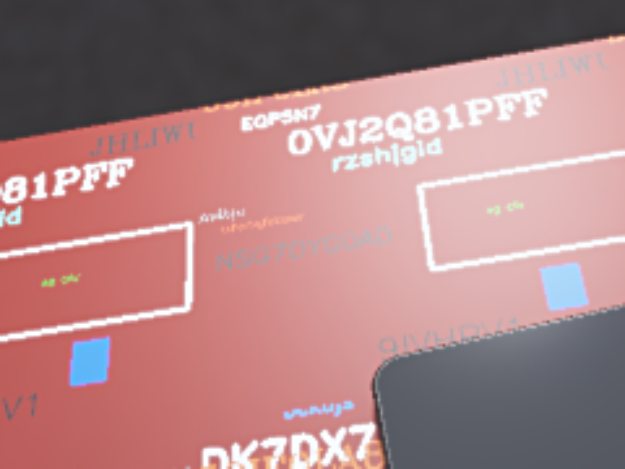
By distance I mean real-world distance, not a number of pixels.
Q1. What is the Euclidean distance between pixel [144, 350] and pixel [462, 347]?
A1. 11 cm

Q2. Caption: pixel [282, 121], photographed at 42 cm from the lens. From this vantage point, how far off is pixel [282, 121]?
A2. 42 cm

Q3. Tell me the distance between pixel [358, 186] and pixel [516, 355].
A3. 9 cm

